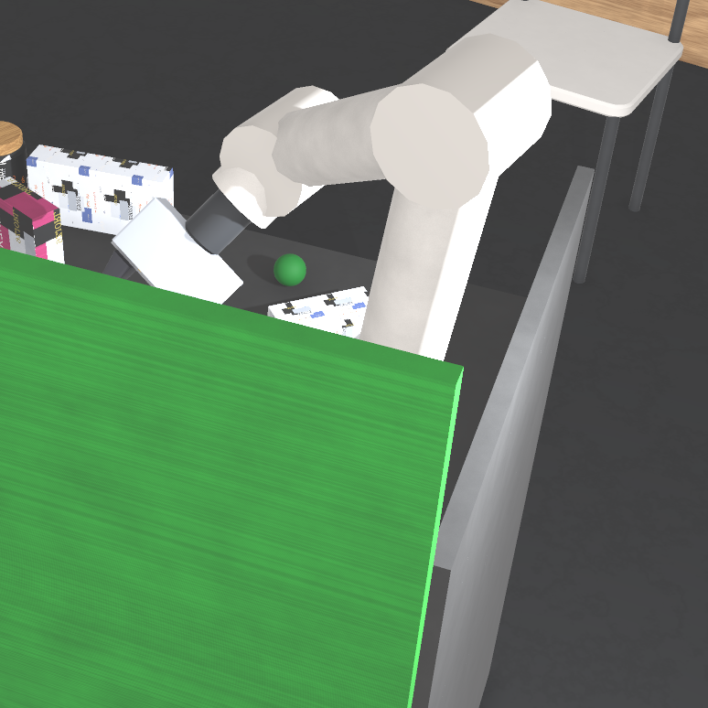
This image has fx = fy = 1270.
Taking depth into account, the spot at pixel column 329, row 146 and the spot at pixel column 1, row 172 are 74.2 centimetres apart.
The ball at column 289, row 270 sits 155.6 centimetres from the camera.
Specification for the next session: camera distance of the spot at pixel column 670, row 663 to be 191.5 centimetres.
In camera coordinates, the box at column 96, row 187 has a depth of 160.6 centimetres.
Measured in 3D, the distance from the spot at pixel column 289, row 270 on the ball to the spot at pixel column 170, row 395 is 68.8 centimetres.
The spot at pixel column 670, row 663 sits 210.5 centimetres from the camera.
